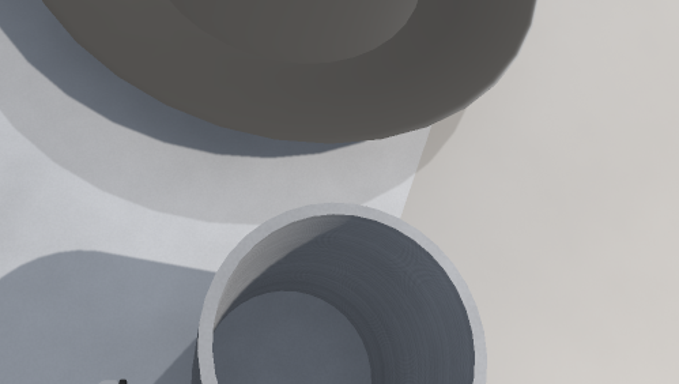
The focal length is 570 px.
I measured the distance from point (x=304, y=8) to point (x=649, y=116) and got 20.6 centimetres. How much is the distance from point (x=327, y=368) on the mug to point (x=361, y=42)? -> 16.6 centimetres
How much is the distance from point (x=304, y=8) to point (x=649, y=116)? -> 20.6 centimetres
